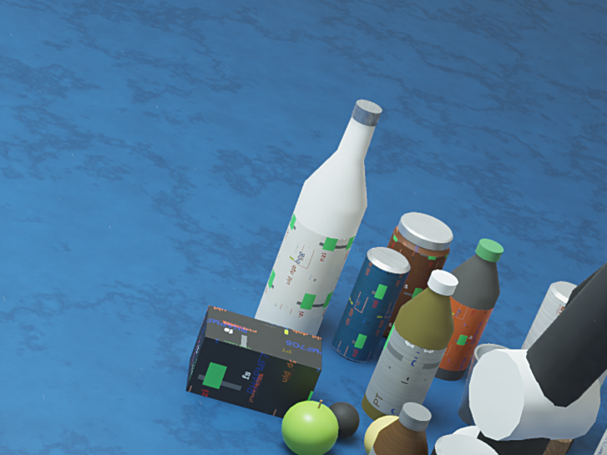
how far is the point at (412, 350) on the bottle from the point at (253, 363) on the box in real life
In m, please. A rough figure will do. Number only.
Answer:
0.2
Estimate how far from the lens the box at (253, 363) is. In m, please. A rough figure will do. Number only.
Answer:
1.8
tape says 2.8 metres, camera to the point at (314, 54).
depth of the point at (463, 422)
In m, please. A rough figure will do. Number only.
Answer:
1.9
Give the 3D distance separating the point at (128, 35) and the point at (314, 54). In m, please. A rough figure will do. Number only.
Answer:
0.3
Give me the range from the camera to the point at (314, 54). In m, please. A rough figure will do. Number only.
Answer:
2.8
